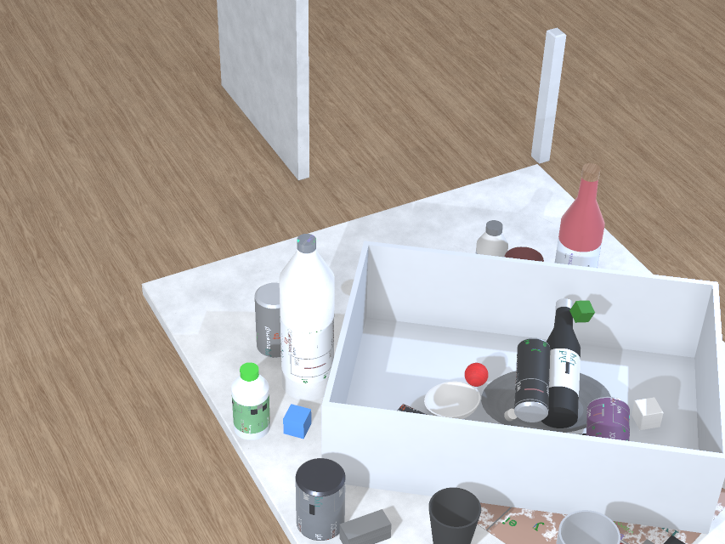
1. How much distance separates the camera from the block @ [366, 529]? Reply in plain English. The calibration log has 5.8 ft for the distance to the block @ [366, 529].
It's 5.8 ft, as stated.
